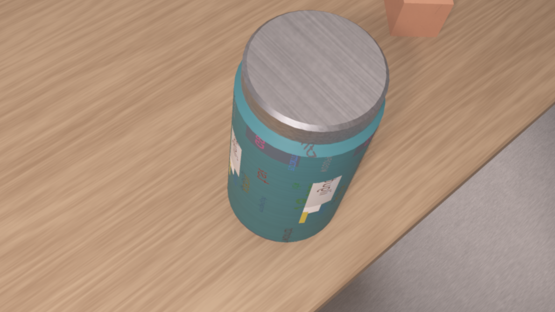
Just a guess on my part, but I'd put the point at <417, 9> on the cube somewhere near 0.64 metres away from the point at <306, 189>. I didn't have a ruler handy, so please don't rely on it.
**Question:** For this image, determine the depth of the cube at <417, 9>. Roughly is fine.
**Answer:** Its depth is about 0.43 metres.

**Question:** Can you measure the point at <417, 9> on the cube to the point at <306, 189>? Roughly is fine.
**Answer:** They're about 0.21 metres apart.

